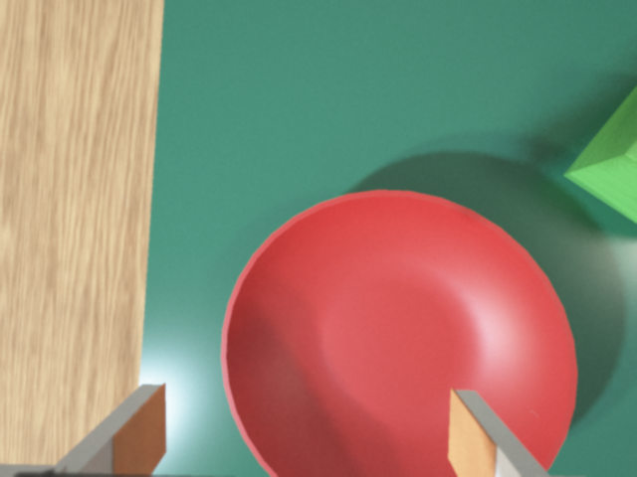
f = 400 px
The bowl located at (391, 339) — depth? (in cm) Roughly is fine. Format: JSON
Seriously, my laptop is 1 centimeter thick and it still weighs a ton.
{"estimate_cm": 24}
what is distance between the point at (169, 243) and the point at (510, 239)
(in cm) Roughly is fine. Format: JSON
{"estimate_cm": 21}
